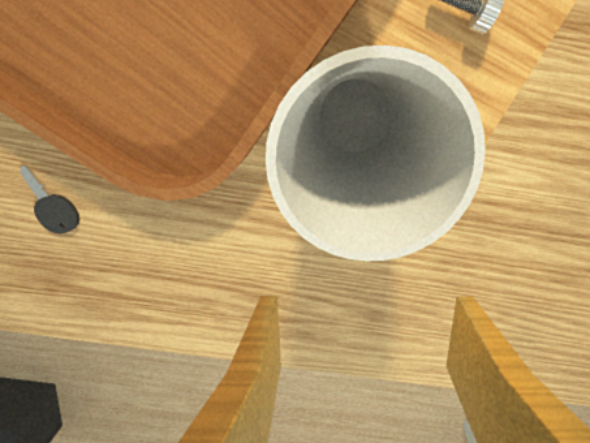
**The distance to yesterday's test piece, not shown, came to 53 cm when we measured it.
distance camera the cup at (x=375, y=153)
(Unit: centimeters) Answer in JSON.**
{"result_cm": 21}

